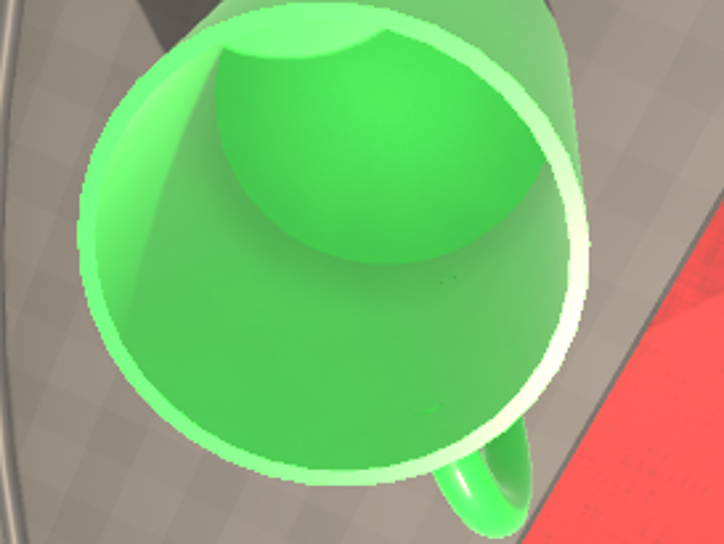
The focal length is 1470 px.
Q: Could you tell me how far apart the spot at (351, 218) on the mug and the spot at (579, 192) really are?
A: 12.6 centimetres
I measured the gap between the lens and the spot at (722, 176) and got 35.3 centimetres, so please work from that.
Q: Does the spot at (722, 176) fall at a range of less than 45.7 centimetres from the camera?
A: yes
